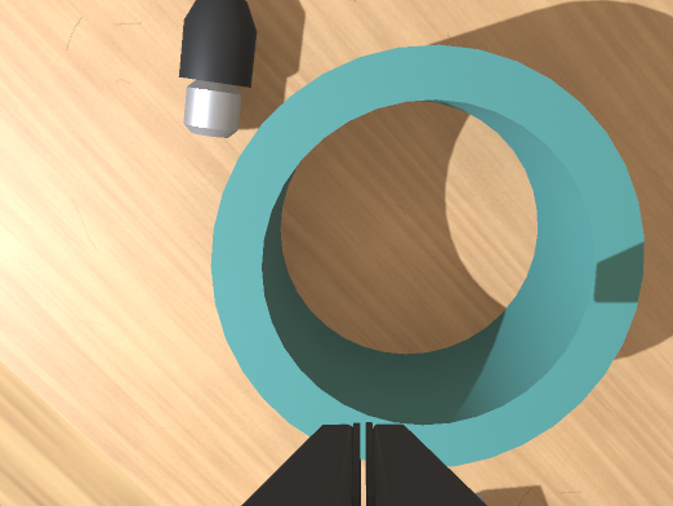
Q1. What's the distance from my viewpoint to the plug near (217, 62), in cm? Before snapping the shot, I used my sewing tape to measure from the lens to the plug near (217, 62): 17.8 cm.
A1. 17.8 cm

